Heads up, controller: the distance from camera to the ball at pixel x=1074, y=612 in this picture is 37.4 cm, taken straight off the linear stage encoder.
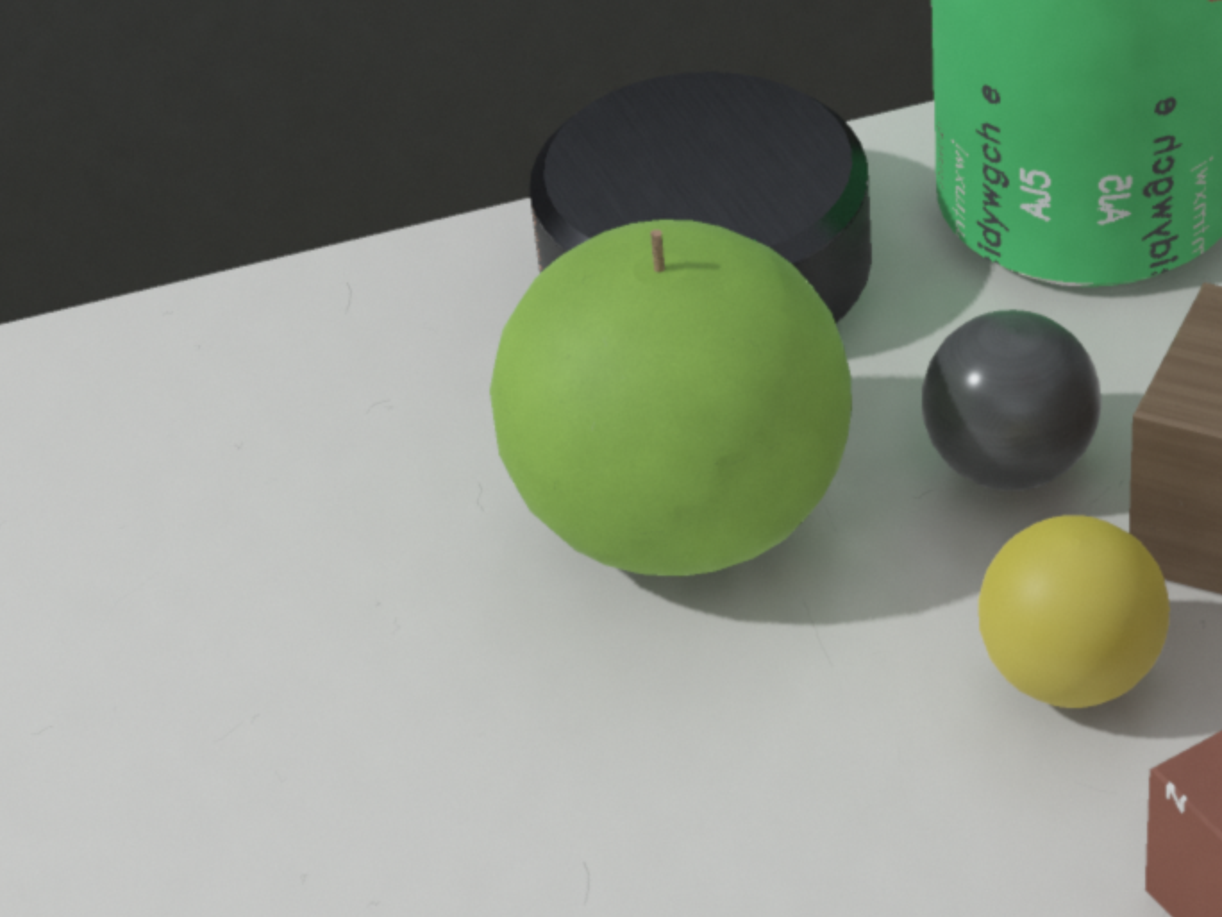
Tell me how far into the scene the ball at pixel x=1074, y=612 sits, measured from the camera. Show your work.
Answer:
Depth ≈ 37.4 cm, as given
There's nothing to calculate: the depth is 37.4 cm.
